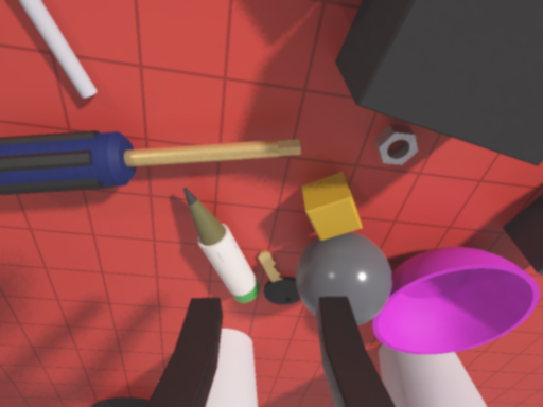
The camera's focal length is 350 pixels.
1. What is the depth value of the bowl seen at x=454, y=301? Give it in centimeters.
roughly 24.1 cm
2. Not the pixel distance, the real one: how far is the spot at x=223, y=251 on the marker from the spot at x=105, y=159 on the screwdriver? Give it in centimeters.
roughly 7.6 cm
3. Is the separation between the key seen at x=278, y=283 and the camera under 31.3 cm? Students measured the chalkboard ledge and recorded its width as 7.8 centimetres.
yes
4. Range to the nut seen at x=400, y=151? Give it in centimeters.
roughly 16.8 cm
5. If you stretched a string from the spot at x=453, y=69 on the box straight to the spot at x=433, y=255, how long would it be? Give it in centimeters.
roughly 11.9 cm
